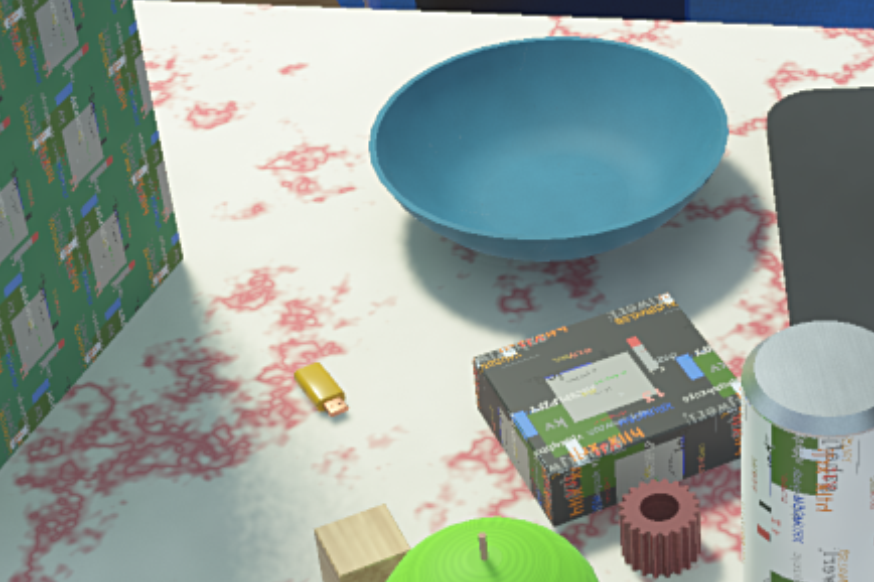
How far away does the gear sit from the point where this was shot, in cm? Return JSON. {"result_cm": 75.2}
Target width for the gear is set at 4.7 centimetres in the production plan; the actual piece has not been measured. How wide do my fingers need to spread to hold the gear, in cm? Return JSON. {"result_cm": 2.8}
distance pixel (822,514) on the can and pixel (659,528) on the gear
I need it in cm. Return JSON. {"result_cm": 11.7}
